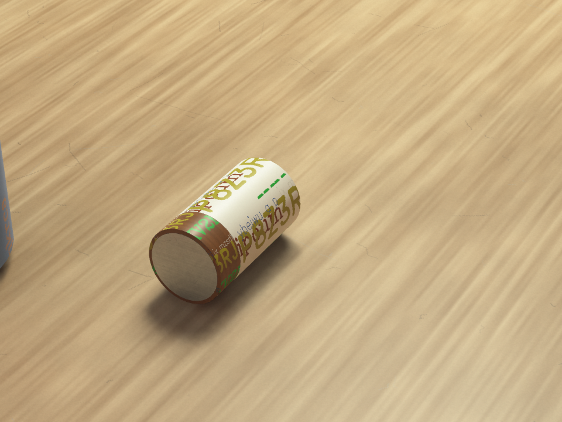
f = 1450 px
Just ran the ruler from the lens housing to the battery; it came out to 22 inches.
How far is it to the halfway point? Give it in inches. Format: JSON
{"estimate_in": 11}
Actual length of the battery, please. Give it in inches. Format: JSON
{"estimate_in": 3}
